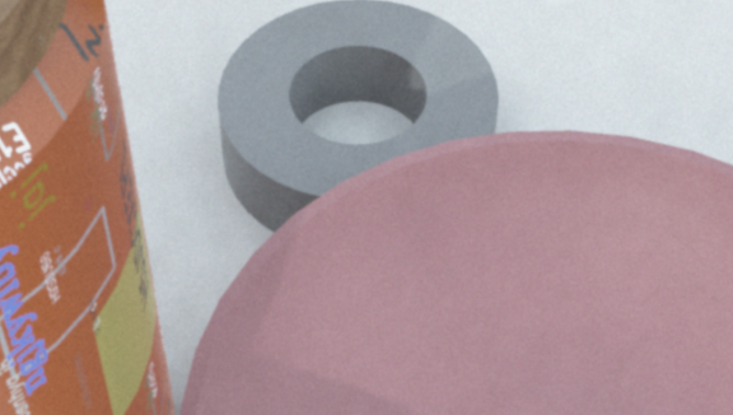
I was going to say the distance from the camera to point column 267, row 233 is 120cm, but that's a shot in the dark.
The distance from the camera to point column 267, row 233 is 34.4cm.
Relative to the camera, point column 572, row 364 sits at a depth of 31.6cm.
